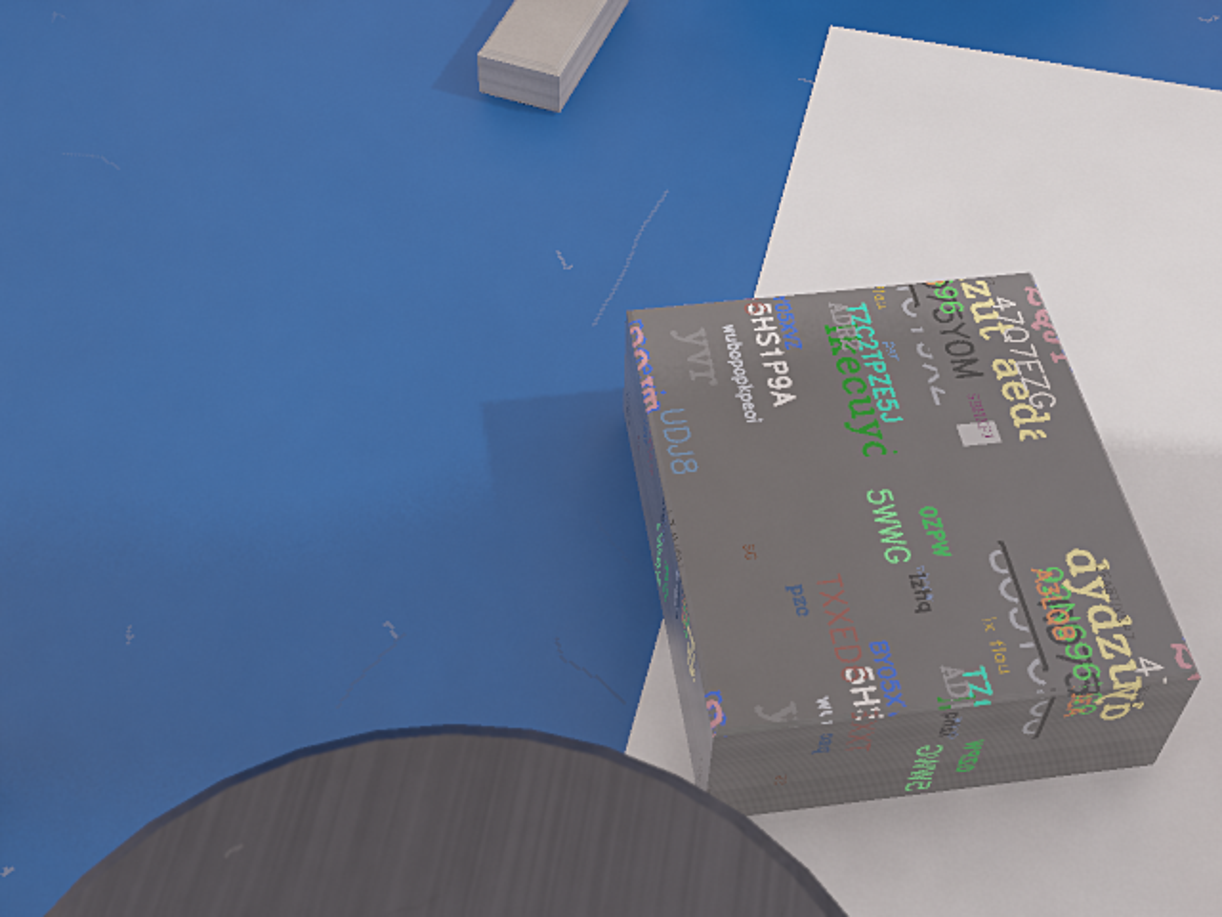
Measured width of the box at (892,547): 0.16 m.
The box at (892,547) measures 0.16 m across.
